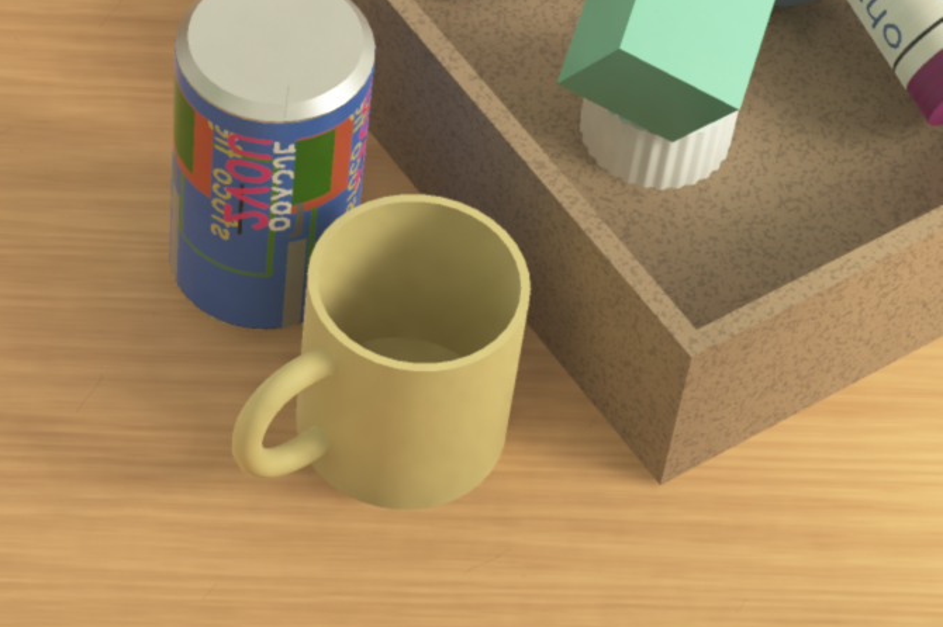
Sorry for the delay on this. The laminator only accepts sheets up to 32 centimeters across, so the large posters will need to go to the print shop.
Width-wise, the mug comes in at 7.2 centimeters.
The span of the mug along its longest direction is 10.7 centimeters.
